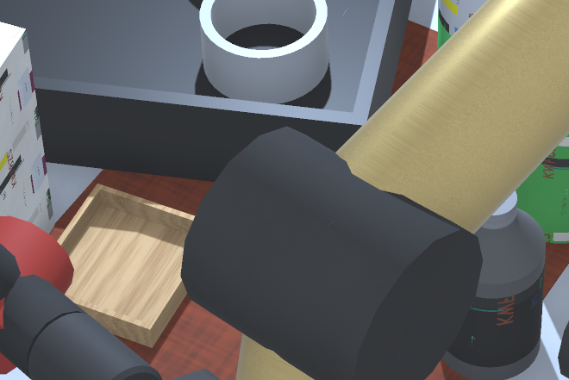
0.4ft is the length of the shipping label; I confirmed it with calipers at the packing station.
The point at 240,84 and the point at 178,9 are 0.4ft apart.
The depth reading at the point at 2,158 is 5.6ft.
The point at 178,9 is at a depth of 6.5ft.
